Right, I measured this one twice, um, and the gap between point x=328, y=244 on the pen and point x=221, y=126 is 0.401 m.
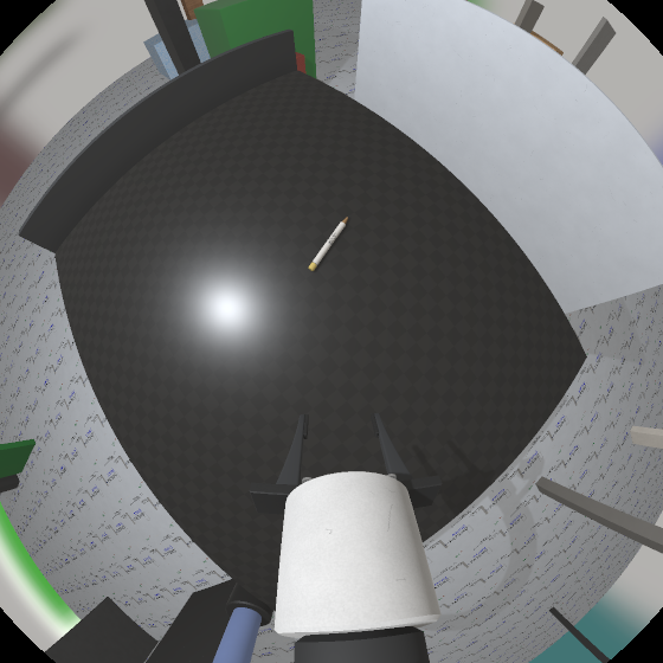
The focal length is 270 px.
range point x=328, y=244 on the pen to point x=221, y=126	0.401 m
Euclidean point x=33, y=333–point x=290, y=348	2.331 m
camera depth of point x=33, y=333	1.123 m
